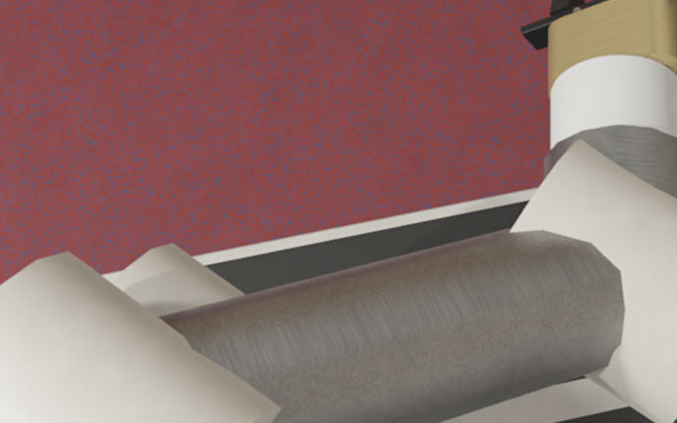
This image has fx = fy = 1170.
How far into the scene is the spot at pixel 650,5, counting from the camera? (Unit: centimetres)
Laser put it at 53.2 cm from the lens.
53.2
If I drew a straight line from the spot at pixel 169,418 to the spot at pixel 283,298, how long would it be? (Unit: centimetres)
7.2
